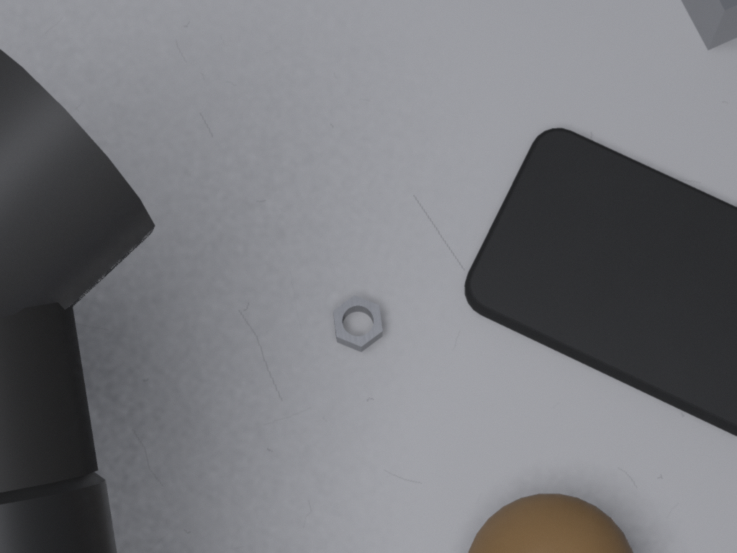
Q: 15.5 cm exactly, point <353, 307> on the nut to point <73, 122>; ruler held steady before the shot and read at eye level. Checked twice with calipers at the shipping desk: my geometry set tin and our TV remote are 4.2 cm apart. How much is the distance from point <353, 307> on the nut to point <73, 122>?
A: 15.5 cm
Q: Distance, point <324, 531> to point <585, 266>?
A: 9.3 cm
